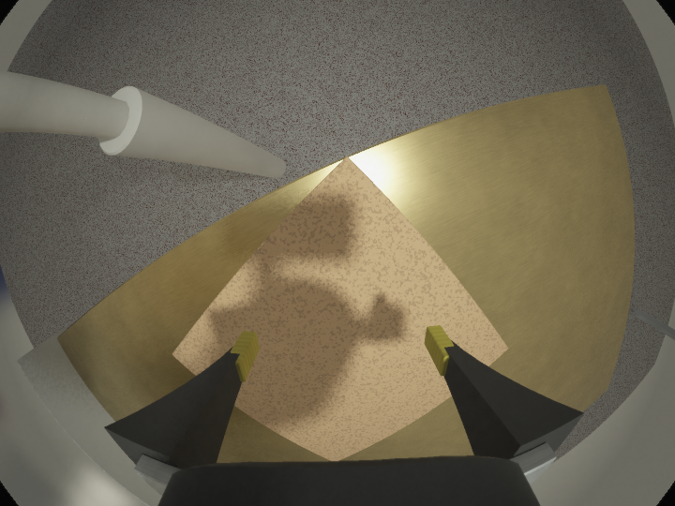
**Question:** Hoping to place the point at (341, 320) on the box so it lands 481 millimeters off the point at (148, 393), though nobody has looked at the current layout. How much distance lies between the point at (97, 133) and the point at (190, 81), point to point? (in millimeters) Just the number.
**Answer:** 1127

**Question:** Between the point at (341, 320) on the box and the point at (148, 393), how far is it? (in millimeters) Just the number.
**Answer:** 413

